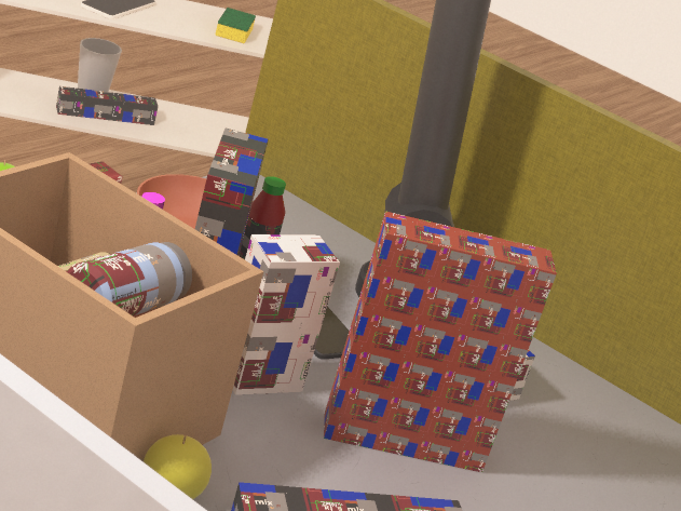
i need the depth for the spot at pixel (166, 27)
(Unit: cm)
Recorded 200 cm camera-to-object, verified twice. 200 cm
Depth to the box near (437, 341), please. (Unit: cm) ~120 cm
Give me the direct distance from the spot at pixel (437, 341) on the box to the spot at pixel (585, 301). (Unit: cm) ~31 cm
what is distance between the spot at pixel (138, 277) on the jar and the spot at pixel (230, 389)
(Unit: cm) ~14 cm
